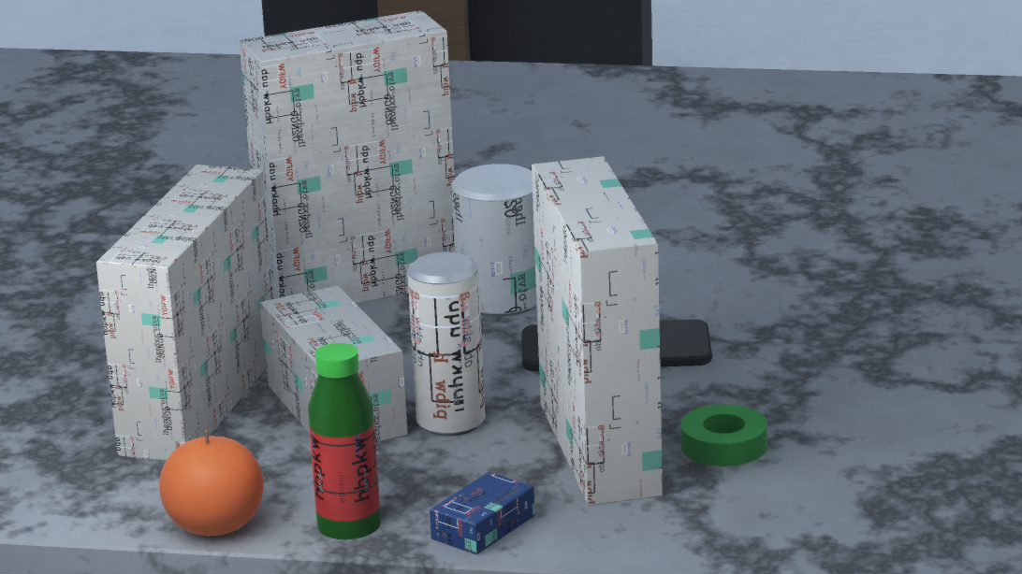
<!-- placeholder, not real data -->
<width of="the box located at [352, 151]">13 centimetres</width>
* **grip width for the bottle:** 4 centimetres
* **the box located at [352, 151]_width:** 17 centimetres
